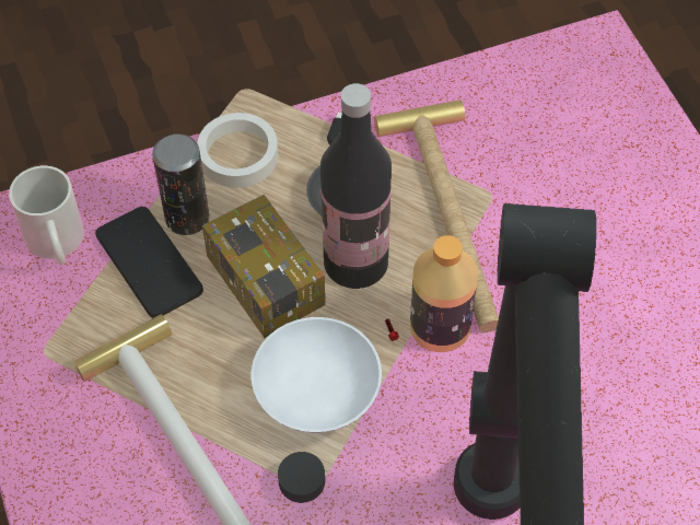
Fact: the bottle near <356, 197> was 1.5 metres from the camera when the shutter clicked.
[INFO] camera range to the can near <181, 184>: 1.6 metres
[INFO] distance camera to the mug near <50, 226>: 1.61 metres
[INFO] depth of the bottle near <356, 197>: 1.5 metres
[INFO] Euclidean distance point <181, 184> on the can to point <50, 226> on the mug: 0.16 metres
